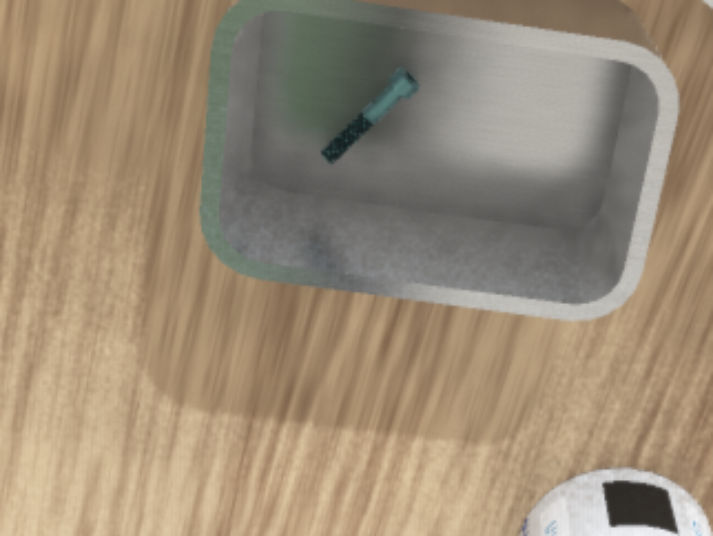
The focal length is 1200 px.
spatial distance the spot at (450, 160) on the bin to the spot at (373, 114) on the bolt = 3.2 cm
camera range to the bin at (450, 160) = 39.4 cm
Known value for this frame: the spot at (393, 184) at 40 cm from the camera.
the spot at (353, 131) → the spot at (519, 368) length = 10.8 cm
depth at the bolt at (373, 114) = 38.2 cm
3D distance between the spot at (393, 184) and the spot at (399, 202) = 0.7 cm
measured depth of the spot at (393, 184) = 40 cm
